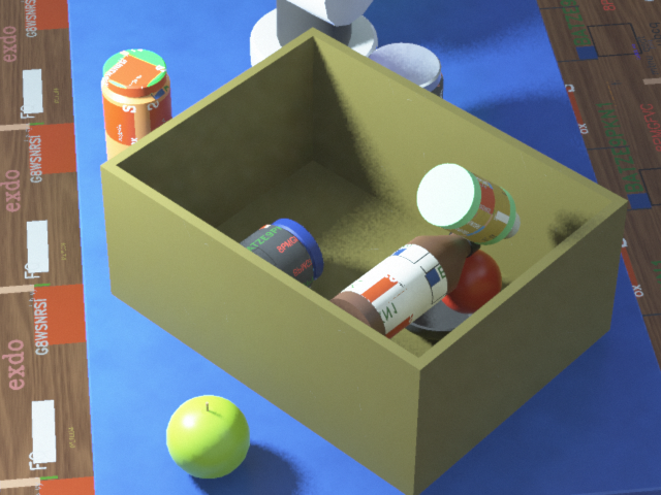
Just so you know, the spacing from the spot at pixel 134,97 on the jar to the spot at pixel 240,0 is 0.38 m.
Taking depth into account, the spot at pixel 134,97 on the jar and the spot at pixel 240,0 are 0.38 m apart.
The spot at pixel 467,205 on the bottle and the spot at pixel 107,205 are 0.36 m apart.
